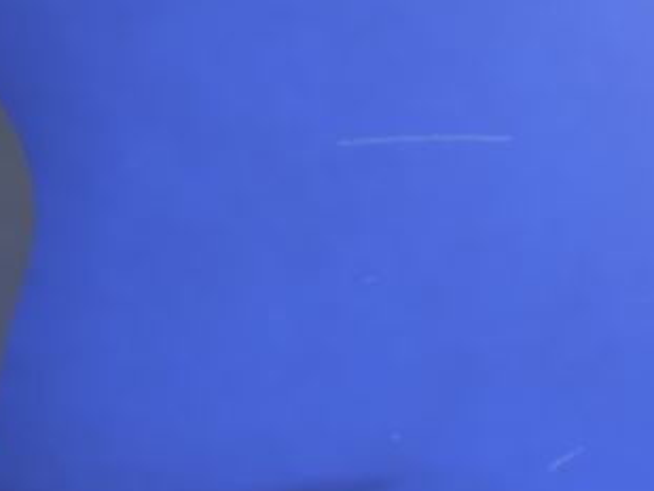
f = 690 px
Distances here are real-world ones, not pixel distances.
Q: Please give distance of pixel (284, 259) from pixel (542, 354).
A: The Euclidean distance from pixel (284, 259) to pixel (542, 354) measures 2.5 inches.
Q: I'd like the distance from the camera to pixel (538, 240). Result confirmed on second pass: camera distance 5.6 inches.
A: Seen from the camera, pixel (538, 240) lies at a depth of 5.6 inches.
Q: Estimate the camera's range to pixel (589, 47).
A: Relative to the camera, pixel (589, 47) sits at a depth of 5 inches.
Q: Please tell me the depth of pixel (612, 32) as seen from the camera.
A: The depth at pixel (612, 32) is 4.9 inches.
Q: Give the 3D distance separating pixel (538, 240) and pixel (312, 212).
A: A straight line from pixel (538, 240) to pixel (312, 212) would be 2 inches long.
